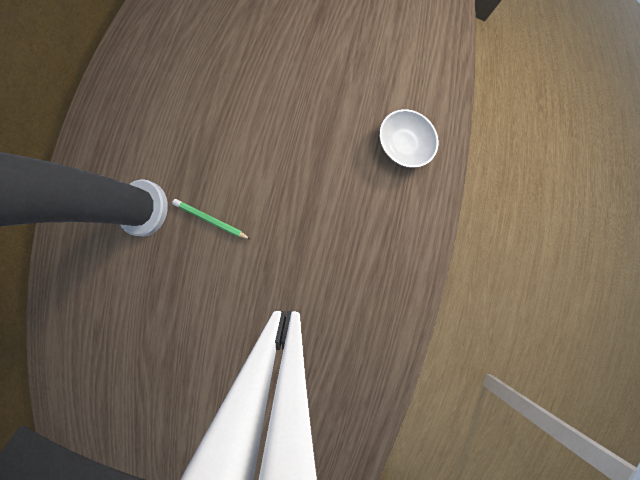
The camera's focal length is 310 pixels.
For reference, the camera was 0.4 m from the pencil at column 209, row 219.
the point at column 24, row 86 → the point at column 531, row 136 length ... 1.99 m
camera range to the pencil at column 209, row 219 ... 0.4 m
